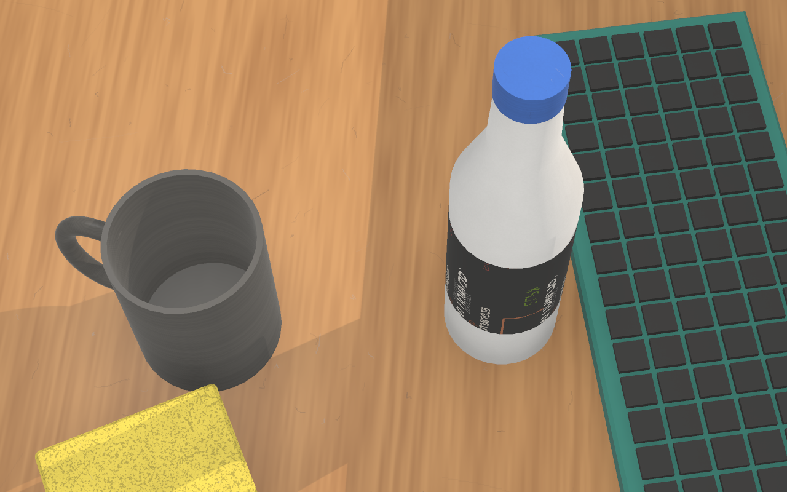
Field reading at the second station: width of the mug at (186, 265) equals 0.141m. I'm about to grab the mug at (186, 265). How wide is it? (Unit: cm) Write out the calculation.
Physical span = 14.1 cm (given)
So the width is 14.1 cm.
